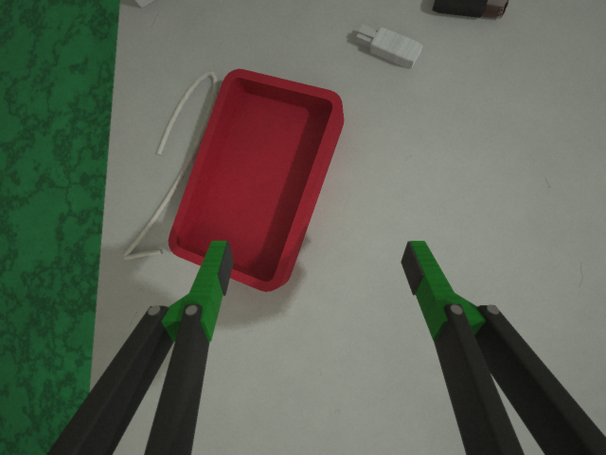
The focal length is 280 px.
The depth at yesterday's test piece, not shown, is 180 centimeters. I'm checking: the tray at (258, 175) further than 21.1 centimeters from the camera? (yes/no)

Yes.

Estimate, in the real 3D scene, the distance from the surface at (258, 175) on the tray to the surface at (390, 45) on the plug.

About 15.5 centimeters.

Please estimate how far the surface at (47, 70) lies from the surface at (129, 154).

About 157.6 centimeters.

